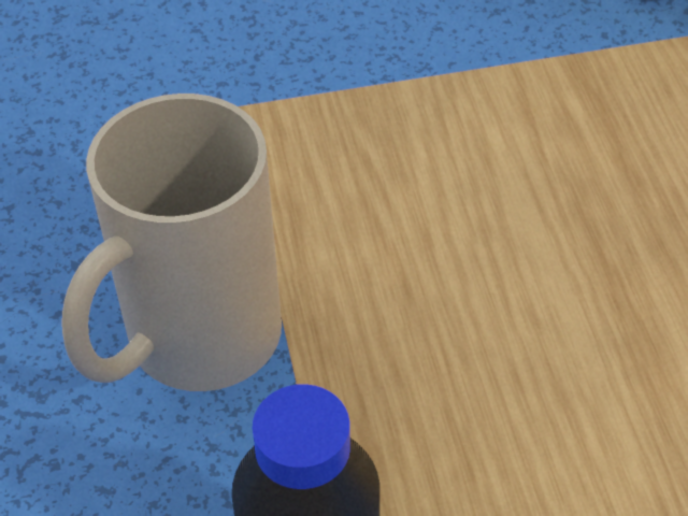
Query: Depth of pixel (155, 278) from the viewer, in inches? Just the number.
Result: 19.6
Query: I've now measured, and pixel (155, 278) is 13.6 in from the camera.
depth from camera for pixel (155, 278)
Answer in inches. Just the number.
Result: 13.6
